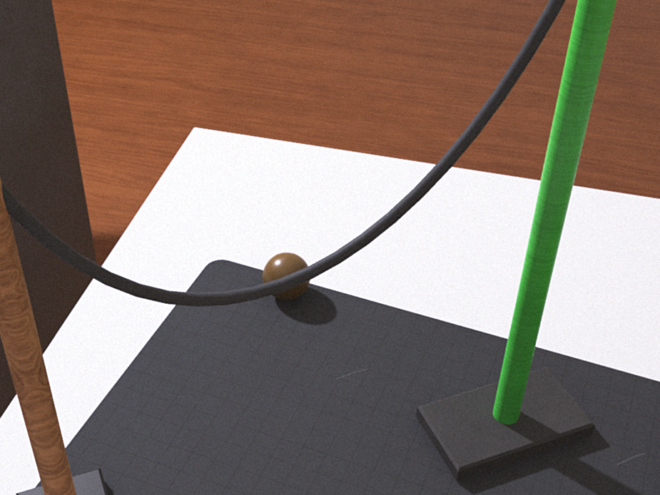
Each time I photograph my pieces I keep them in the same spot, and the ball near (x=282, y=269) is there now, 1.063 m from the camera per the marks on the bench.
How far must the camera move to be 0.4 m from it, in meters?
0.663 m
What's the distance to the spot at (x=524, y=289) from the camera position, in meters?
0.829 m
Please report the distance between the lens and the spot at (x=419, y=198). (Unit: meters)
0.709 m
